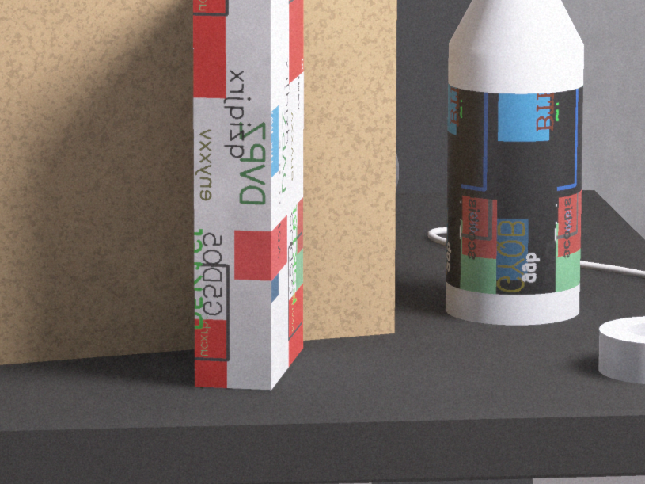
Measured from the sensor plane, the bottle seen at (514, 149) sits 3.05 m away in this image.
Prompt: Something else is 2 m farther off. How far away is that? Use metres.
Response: 5.05 m

